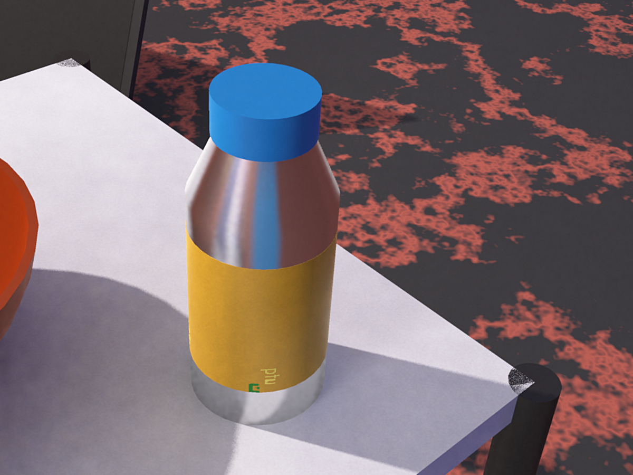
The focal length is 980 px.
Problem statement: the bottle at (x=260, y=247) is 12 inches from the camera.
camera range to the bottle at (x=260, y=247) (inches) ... 12
